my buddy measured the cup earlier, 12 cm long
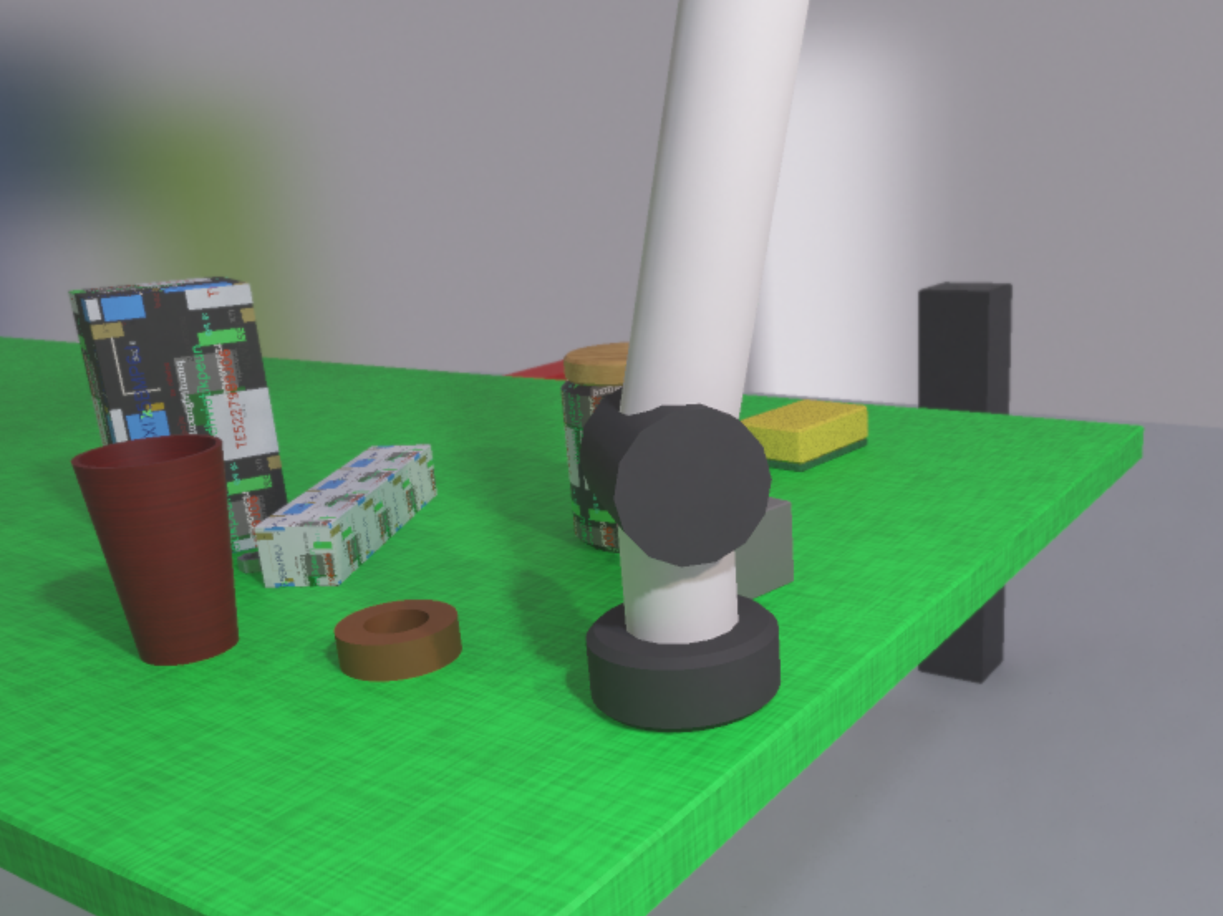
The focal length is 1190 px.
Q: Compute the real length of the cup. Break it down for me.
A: True span ~ 12.0 cm (from the question)
No estimate is needed, so the answer is 12.0 cm.
